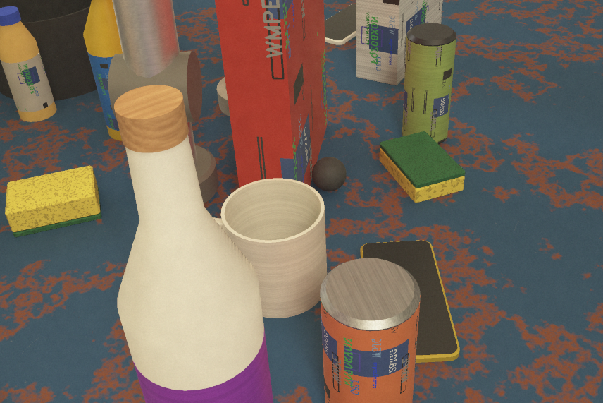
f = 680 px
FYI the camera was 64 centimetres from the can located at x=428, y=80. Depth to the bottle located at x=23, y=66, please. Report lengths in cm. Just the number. 73
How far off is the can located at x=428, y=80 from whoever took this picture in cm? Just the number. 64
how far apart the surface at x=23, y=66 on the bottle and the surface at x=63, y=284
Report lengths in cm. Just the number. 30
